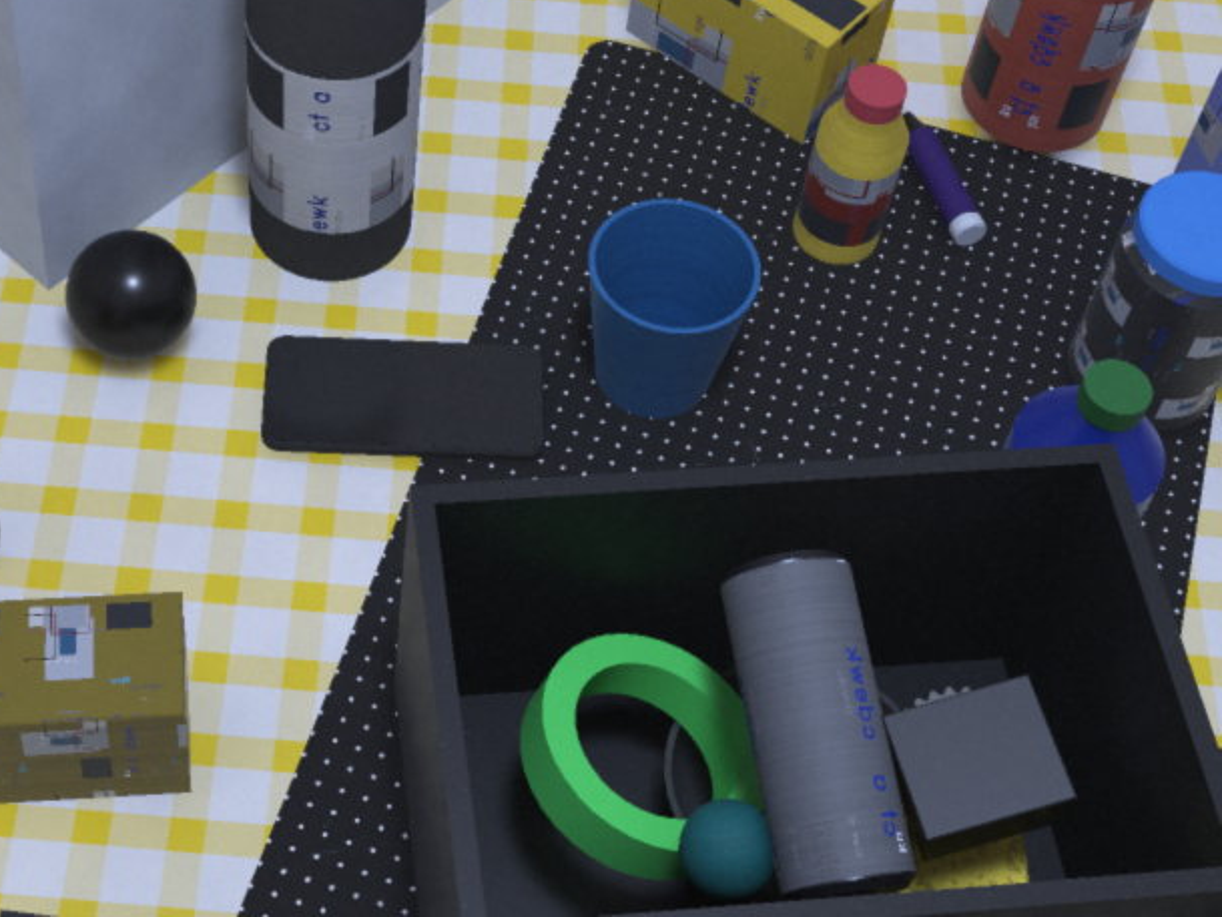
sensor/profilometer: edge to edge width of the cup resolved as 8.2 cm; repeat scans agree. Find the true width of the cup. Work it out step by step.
Real size = 8.2 cm (as stated)
No estimate is needed, so the answer is 8.2 cm.
